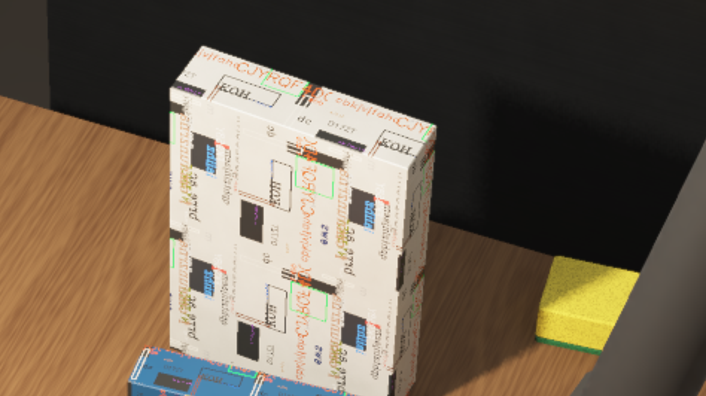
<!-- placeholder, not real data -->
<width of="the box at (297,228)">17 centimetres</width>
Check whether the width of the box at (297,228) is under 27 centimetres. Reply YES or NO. YES
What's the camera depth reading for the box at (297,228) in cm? 252
